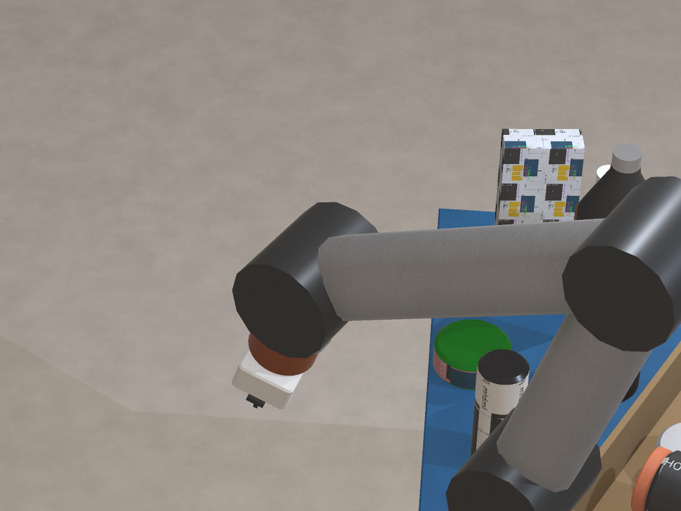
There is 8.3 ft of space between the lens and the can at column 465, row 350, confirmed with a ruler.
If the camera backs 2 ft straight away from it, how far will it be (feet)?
10.3 ft
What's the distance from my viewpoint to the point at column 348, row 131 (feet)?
14.4 ft
